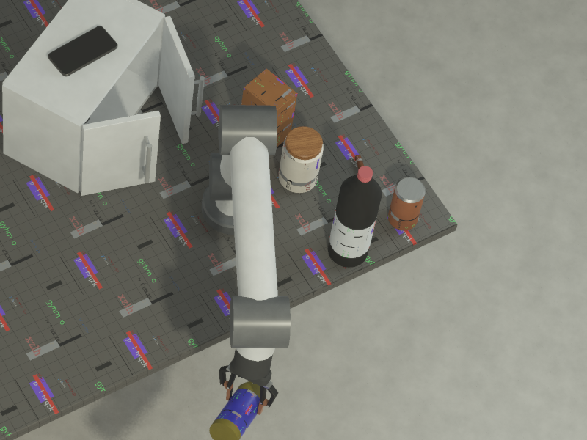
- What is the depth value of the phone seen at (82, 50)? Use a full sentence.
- The z-distance from the camera to the phone seen at (82, 50) is 16.1 feet.
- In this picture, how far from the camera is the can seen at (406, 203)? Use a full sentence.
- The z-distance from the camera to the can seen at (406, 203) is 16.2 feet.
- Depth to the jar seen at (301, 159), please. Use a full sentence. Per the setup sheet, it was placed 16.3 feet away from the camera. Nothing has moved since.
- The scene depth at the jar seen at (301, 159) is 16.3 feet.
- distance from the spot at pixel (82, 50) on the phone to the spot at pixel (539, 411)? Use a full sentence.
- The segment joining the spot at pixel (82, 50) on the phone and the spot at pixel (539, 411) has a length of 5.1 feet.
